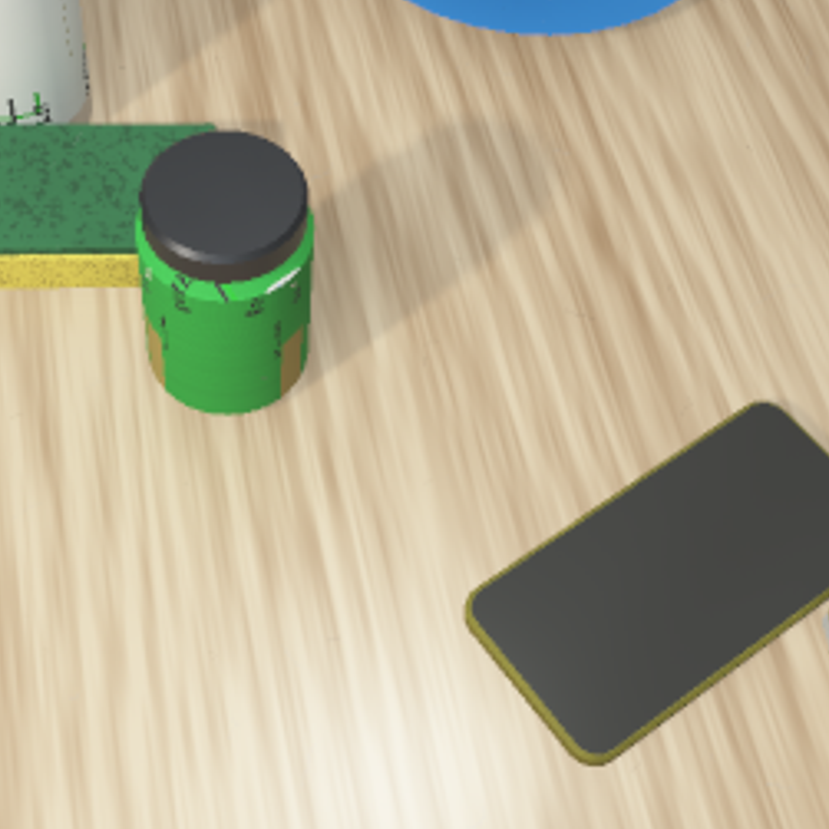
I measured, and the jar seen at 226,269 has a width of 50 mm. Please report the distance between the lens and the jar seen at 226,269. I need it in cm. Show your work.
Real size = 5.0 cm (your figure)
Edges: (140, 272), (312, 272)
Size in the image = 312 − 140 = 172 px
Focal length ≈ 1570 px
Depth = focal length × real size / size in the image = 1570 × 5.0 / 172 = 45.6 cm
